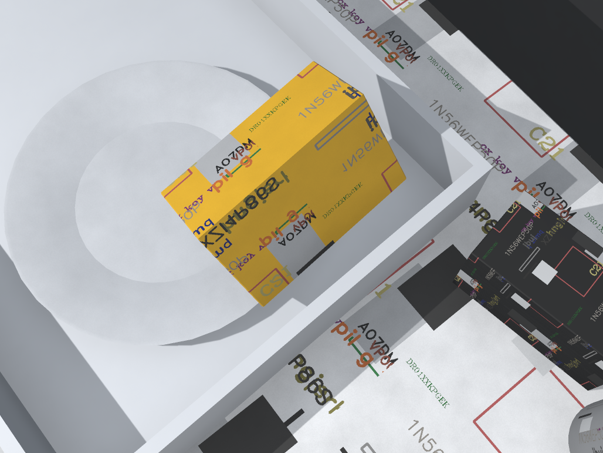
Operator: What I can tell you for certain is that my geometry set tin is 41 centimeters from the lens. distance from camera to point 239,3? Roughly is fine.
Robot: 70 centimeters.
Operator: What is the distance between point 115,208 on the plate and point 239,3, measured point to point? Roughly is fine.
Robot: 24 centimeters or so.
